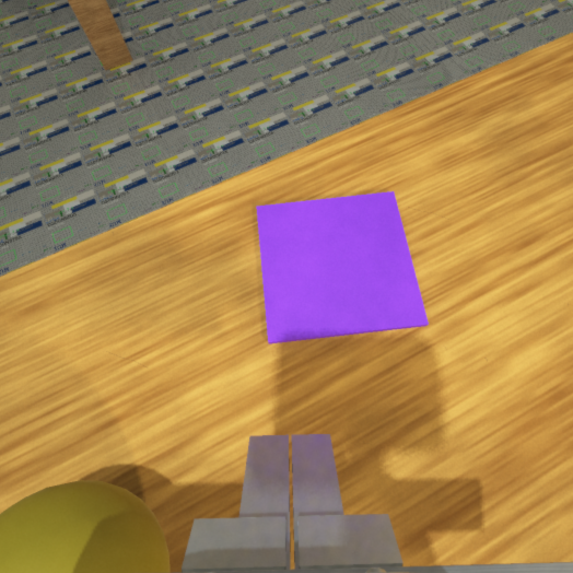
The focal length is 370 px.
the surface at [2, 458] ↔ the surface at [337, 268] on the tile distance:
189mm
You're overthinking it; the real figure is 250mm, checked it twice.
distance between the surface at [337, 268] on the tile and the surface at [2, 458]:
250mm
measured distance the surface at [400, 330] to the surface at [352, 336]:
34mm
